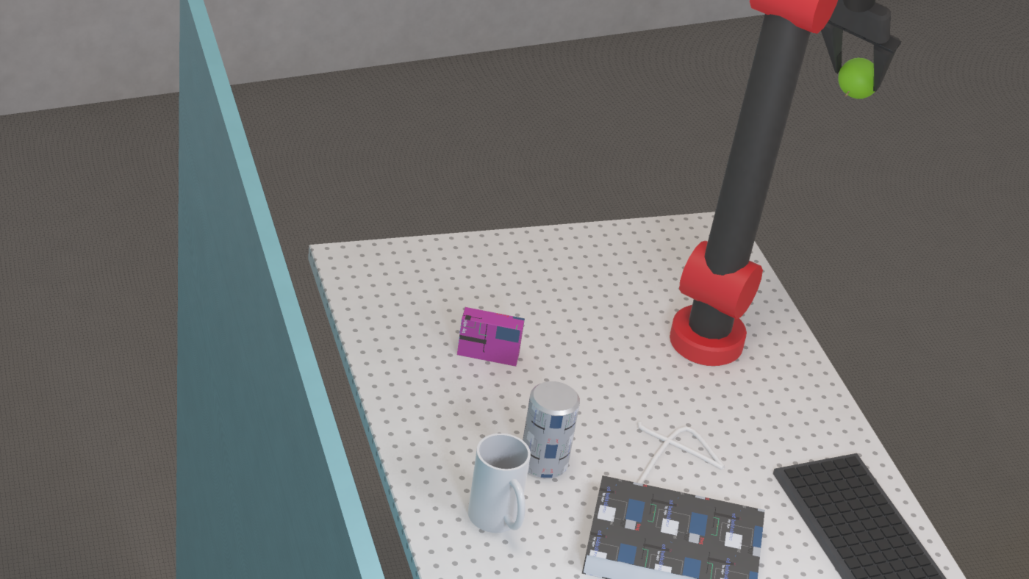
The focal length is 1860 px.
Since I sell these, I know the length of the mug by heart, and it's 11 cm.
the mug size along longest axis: 11 cm
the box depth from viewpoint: 228 cm
